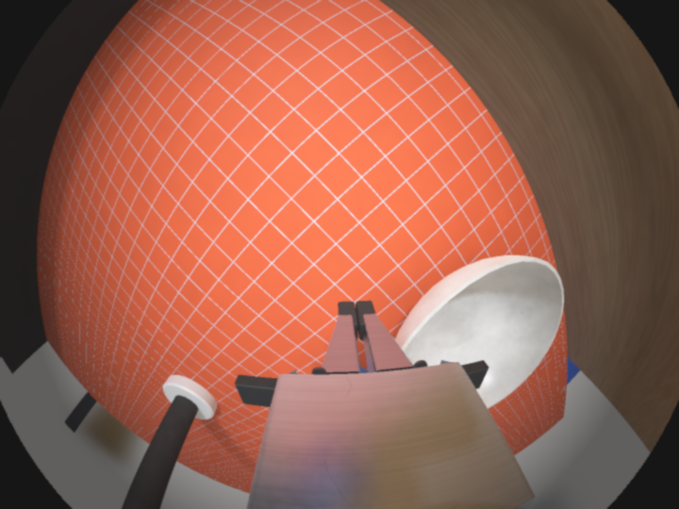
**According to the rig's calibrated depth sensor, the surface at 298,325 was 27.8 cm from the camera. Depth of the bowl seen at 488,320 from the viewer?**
The depth is 28.3 cm.

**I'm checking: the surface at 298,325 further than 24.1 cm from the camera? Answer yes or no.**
yes

